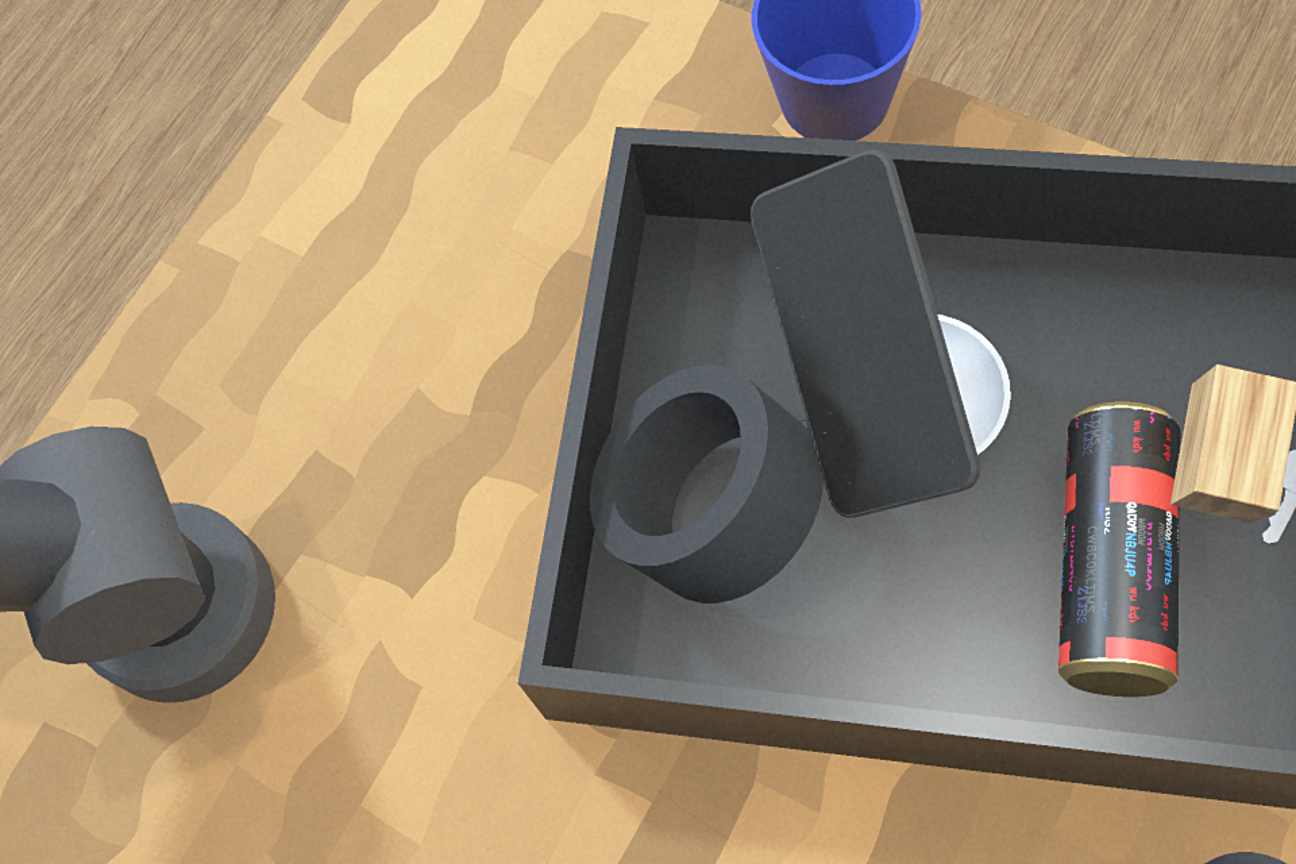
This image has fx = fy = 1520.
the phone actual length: 16 centimetres
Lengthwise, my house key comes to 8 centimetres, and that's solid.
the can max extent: 14 centimetres
